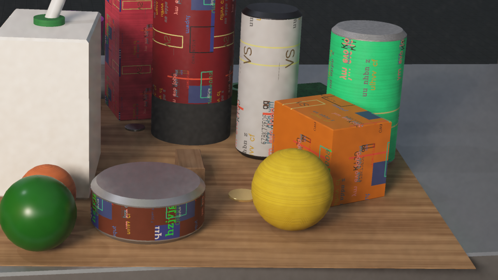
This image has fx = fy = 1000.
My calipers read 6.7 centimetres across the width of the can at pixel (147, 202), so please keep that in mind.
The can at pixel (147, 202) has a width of 6.7 centimetres.
